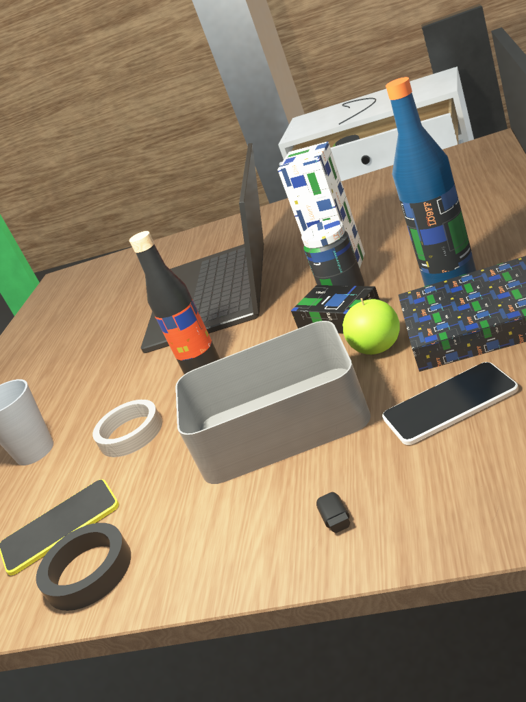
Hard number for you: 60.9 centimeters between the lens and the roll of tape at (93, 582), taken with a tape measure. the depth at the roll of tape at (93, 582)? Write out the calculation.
Distance from the camera ≈ 60.9 cm (your figure)
No estimate is needed, so the answer is 60.9 cm.
